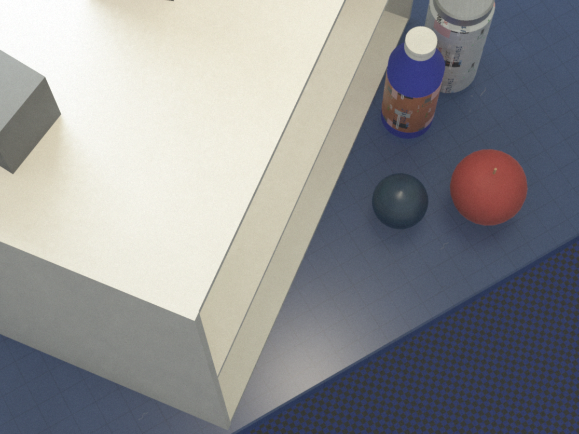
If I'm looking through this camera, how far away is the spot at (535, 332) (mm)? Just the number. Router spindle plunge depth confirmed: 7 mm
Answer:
2038
